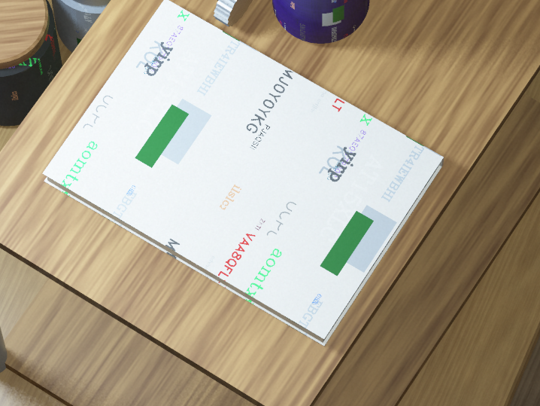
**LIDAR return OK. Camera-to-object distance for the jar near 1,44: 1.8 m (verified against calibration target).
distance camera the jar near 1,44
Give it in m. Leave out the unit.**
1.8

